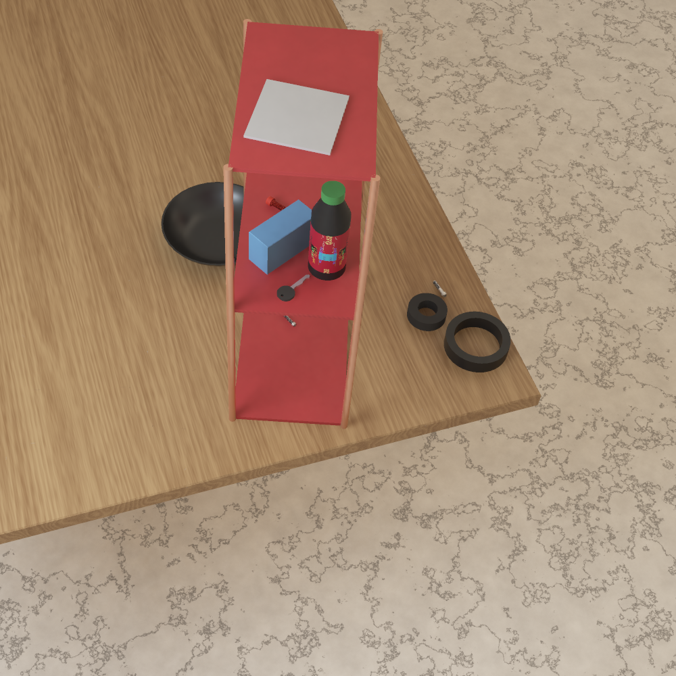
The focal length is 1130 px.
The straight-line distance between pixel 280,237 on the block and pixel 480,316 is 0.4 m.
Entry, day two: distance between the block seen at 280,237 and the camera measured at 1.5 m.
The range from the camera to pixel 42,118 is 2.1 m.
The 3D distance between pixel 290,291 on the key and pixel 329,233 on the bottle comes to 0.1 m.
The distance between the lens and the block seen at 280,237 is 1.5 m.
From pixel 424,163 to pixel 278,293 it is 1.9 m.
